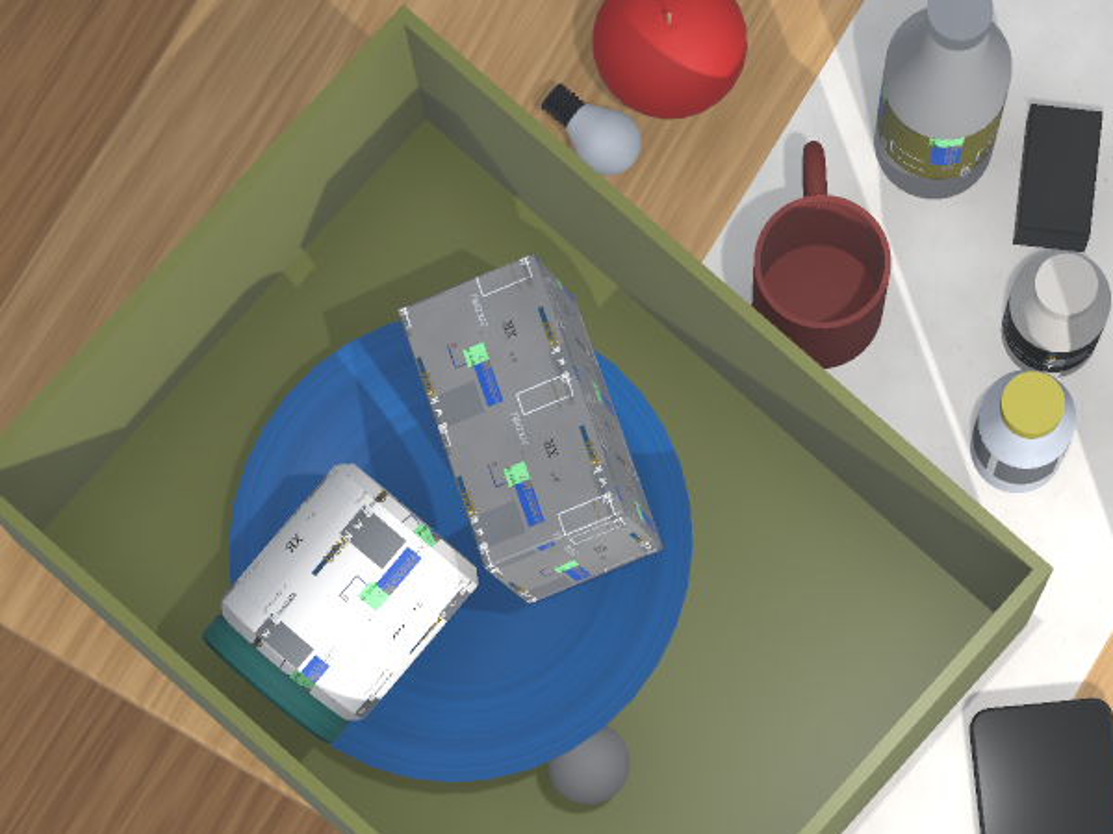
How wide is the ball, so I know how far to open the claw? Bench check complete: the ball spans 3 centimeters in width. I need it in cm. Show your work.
True span ~ 3.0 cm (from the question)
There's nothing to calculate: the width is 3.0 cm.
